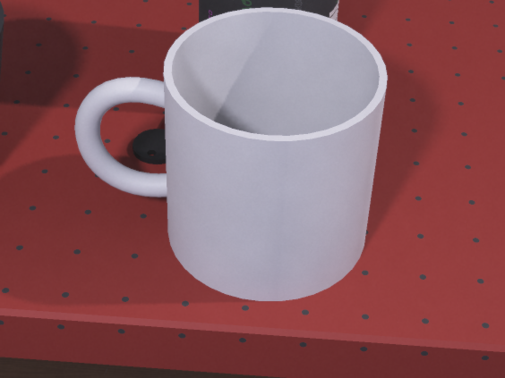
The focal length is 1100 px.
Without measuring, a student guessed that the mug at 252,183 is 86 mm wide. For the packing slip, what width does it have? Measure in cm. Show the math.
Distance ≈ 42.9 cm
Endpoints: (75, 127), (374, 168)
Span in pixels = √((374 − 75)² + (168 − 127)²) = 302 px
Physical span = distance × span in pixels ÷ focal length = 42.9 × 302 ÷ 1100 = 11.8 cm
